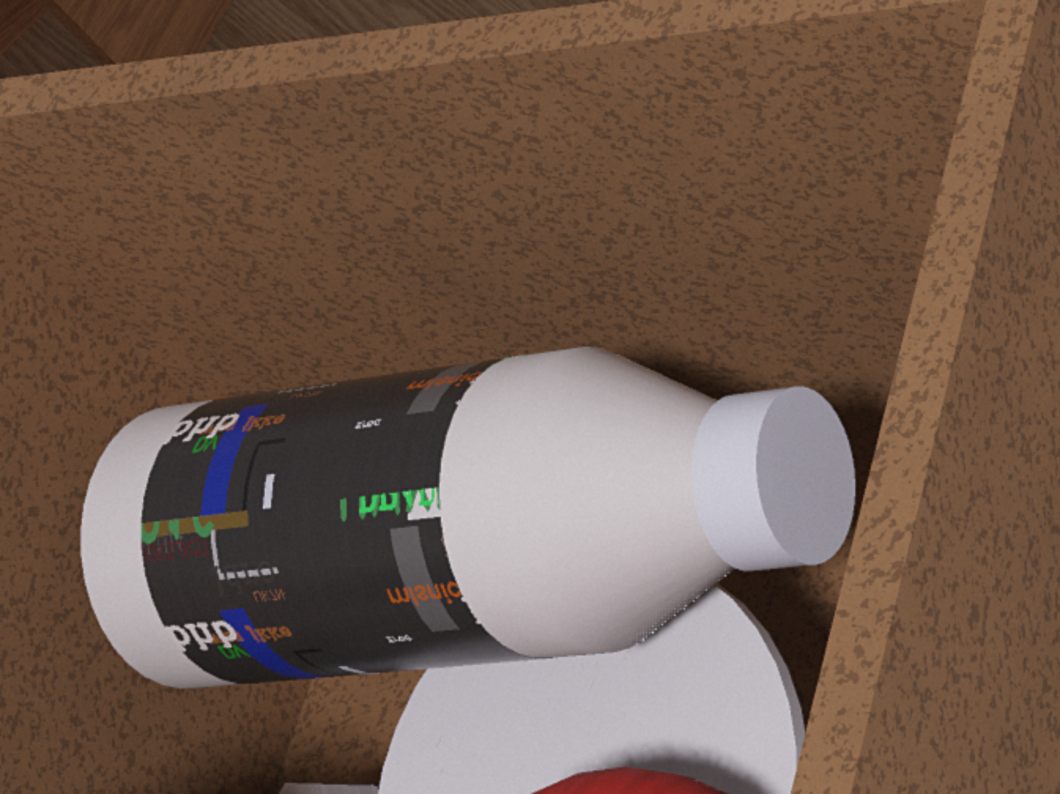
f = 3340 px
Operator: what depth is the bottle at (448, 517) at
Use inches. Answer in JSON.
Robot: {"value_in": 22.3}
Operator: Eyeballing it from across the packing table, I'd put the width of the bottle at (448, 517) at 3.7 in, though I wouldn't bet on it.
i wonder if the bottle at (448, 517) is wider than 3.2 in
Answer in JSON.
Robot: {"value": false}
